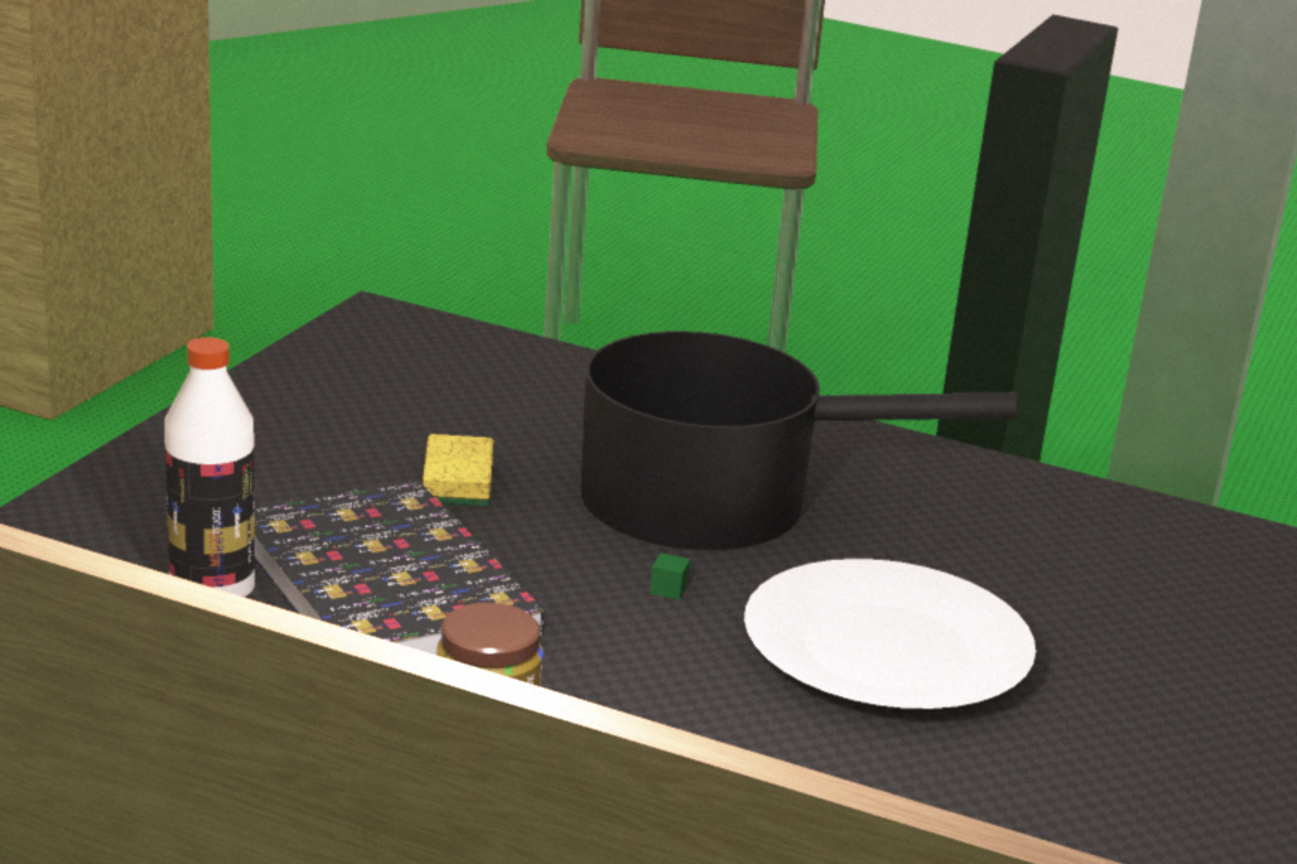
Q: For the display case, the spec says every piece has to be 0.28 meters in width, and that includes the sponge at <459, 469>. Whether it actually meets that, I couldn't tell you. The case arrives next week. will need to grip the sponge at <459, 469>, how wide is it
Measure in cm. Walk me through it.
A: Depth ≈ 188.2 cm
Edges: (423, 468), (491, 472)
Apparent span = √((491 - 423)² + (472 - 468)²) = 68 px
Focal length ≈ 2210 px
Real span = depth · apparent span / focal length = 188.2 · 68 / 2210 = 5.8 cm
